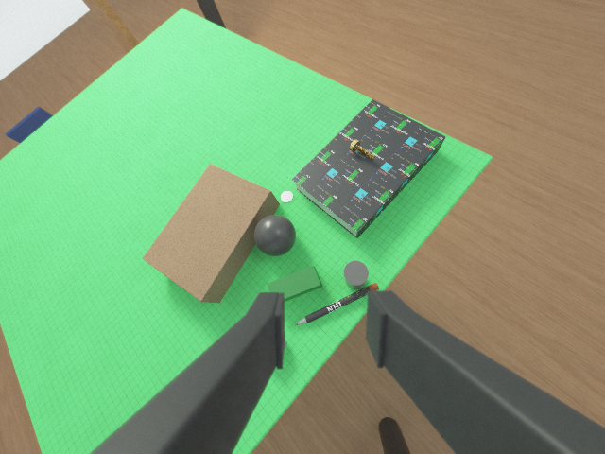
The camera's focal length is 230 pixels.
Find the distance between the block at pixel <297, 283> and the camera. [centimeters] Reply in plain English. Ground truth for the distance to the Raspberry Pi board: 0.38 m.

About 34 cm from the camera.

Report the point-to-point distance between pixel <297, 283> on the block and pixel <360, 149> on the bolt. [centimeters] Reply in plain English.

approx 23.4 cm

